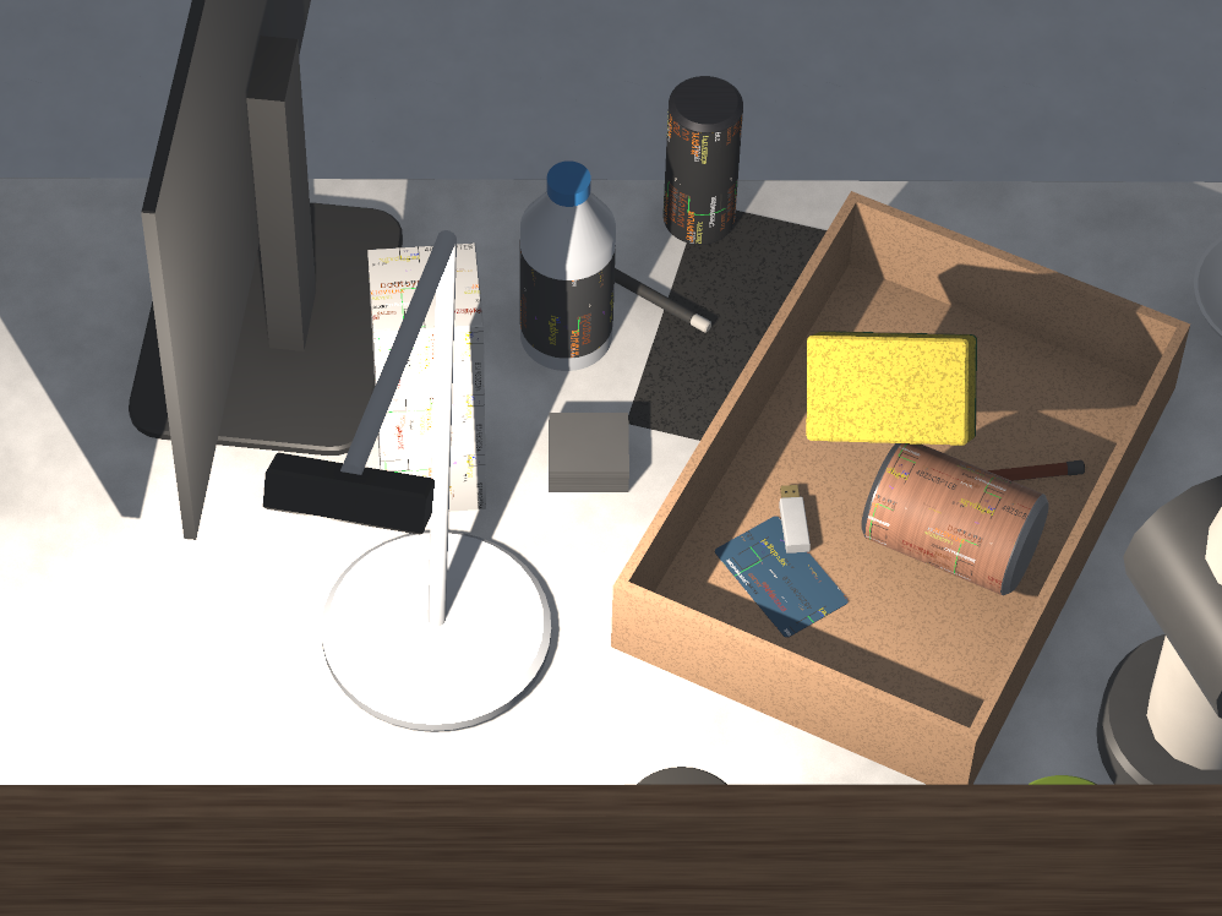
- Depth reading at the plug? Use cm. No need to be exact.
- Depth: 251 cm.
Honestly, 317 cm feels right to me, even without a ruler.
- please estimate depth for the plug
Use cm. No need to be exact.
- It's 251 cm away.
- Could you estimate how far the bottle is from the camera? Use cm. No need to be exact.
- 251 cm, roughly.
